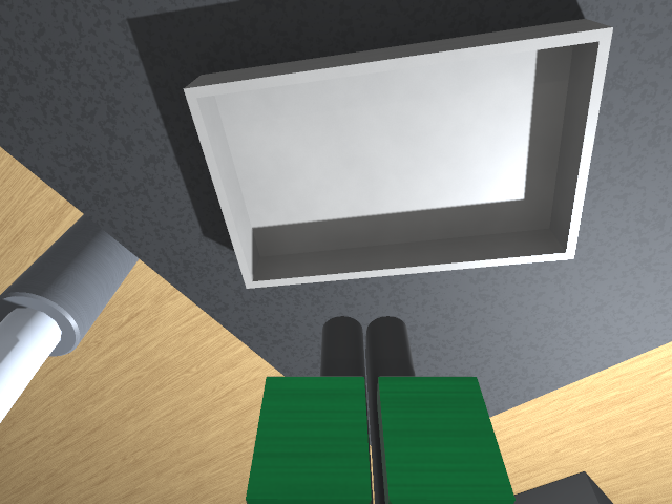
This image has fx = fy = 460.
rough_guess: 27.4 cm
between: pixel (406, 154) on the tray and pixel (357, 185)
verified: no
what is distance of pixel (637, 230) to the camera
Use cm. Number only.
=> 40.7
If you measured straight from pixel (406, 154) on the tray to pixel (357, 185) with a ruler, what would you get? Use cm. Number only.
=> 4.8
